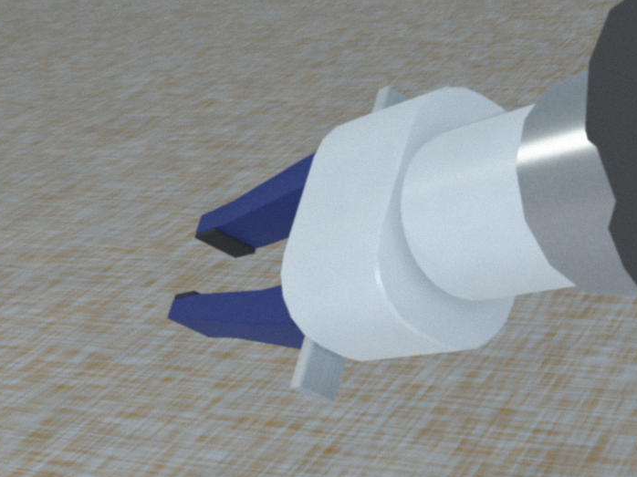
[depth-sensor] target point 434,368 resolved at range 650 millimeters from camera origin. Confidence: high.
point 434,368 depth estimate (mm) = 650
